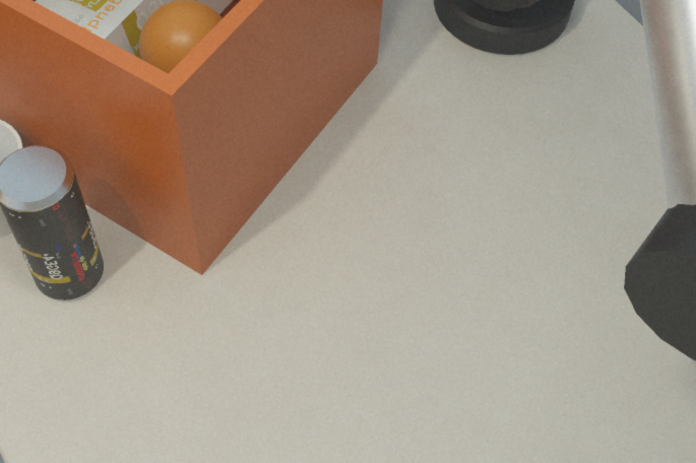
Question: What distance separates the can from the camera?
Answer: Its depth is about 66.7cm.

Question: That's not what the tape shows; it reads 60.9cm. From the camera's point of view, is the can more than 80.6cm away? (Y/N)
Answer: N

